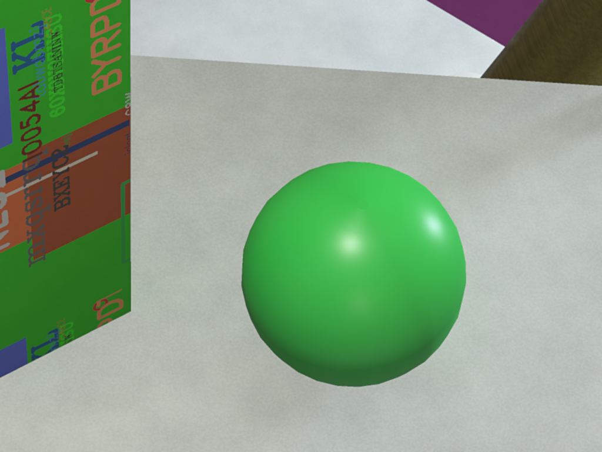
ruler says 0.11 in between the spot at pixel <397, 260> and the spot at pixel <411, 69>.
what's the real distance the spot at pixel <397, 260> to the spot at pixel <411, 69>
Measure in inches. That 0.11 in doesn't fit this picture. I'd estimate 22.6 in.
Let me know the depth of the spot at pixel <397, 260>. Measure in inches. 26.8 in.
